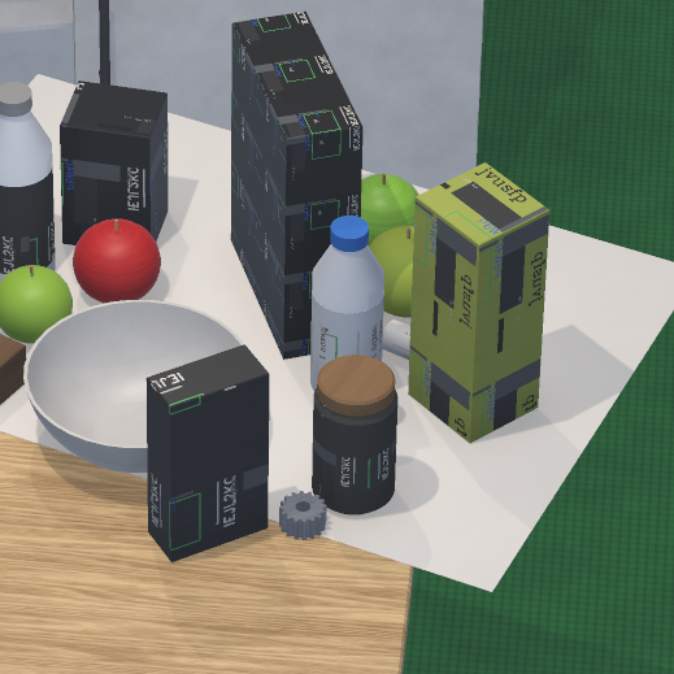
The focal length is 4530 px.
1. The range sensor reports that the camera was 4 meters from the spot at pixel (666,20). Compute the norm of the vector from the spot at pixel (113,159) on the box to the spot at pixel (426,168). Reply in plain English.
1 meter
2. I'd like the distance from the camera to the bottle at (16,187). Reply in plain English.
2.7 meters from the camera.
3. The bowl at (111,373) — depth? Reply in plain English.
It's 2.7 meters away.
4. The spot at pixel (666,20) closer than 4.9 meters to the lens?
yep
